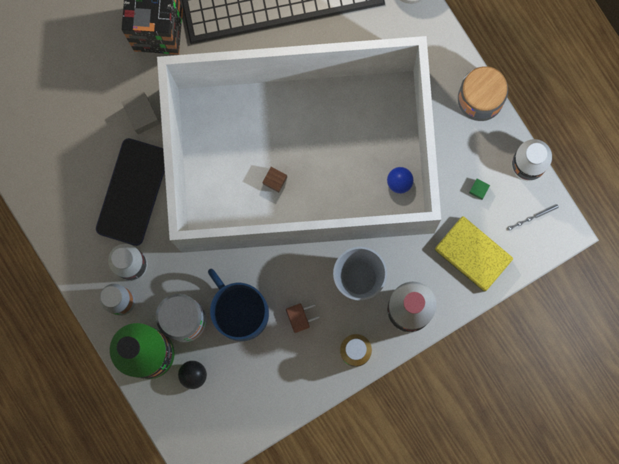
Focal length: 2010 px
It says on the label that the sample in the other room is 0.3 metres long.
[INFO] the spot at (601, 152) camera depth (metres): 3.7
